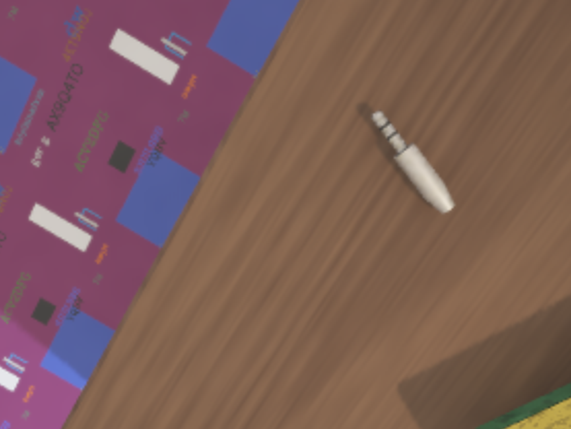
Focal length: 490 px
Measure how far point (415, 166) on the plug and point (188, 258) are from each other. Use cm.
Approx. 7.6 cm

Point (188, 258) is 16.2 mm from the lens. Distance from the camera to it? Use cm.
About 16.2 cm, going by the photo. Is 16.2 mm a typo?

